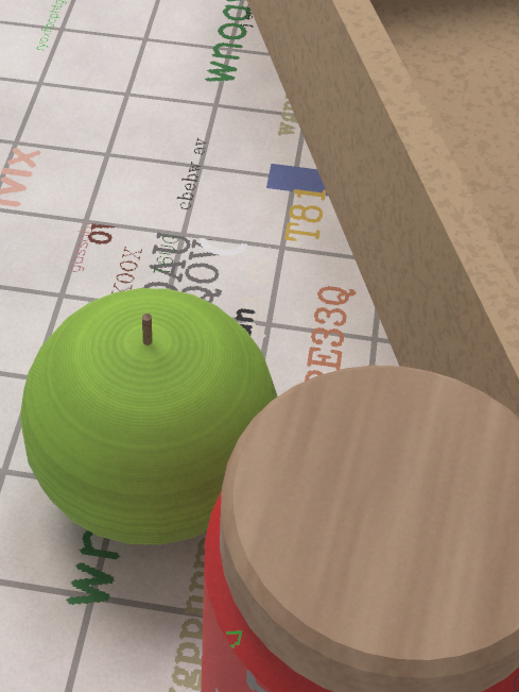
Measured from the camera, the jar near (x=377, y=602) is 0.198 meters away.
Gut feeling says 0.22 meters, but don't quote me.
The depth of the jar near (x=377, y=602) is 0.198 meters.
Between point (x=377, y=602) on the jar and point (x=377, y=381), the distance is 0.044 meters.
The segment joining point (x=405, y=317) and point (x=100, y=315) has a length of 0.108 meters.
